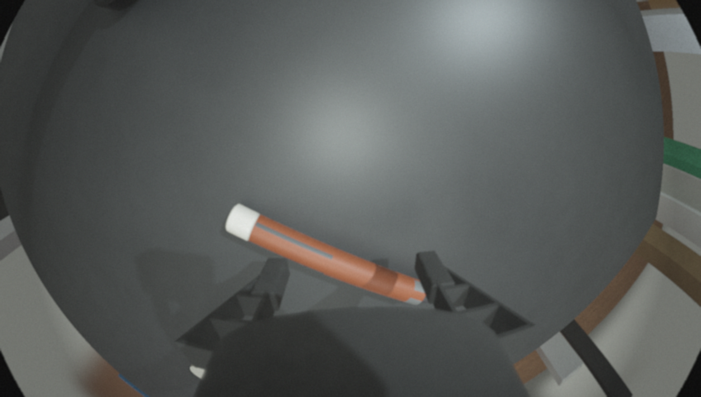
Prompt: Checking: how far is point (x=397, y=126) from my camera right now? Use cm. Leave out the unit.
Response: 11.6

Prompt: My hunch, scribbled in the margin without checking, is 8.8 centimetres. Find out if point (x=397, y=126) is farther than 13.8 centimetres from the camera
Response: No

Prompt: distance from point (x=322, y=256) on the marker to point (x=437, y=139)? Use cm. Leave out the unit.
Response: 8.8

